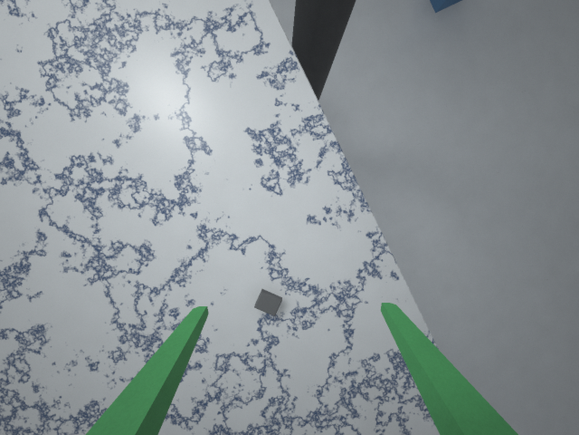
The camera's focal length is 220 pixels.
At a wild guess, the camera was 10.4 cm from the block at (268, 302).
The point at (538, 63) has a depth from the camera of 117 cm.
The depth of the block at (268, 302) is 28.6 cm.
